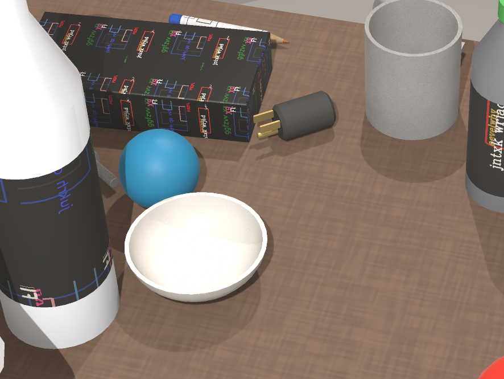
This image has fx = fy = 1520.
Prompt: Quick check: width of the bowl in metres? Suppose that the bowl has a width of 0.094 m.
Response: No need to estimate: it's 0.094 m.

